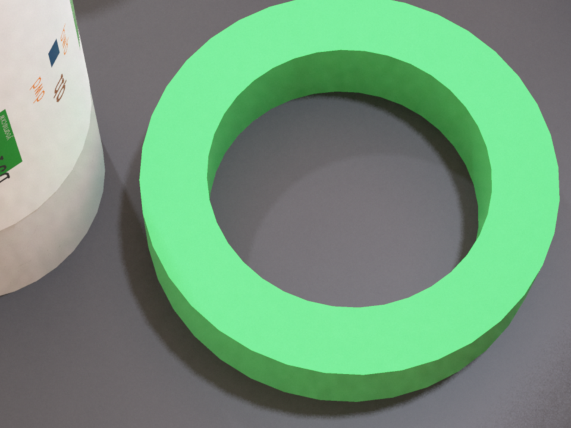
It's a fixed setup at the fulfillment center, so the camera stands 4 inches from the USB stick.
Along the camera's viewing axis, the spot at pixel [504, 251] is 15 inches out.
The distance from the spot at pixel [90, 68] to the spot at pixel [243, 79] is 2 inches.
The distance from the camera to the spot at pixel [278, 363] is 14 inches.
